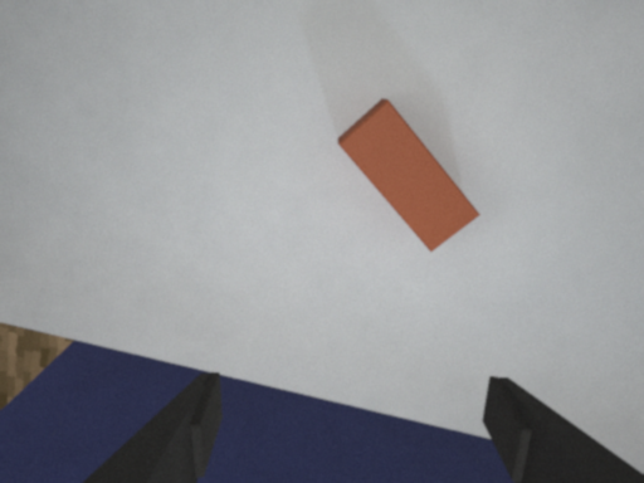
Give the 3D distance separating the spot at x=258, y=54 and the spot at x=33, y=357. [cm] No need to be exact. 158
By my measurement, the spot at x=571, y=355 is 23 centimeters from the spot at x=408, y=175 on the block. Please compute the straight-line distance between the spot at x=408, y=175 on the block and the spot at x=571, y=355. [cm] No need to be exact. 23
